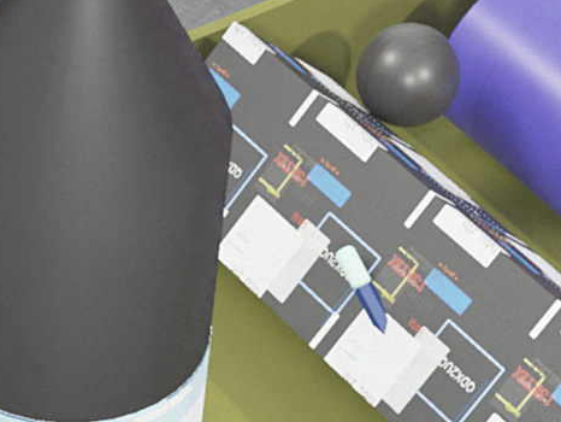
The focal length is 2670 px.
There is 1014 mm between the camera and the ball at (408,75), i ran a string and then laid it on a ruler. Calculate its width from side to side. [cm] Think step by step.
Depth = 101.4 cm (given)
Edge pixels: (356, 75), (460, 75)
Size in pixels = 460 - 356 = 104 px
Real size = depth * size in pixels / focal length = 101.4 * 104 / 2670 = 3.9 cm
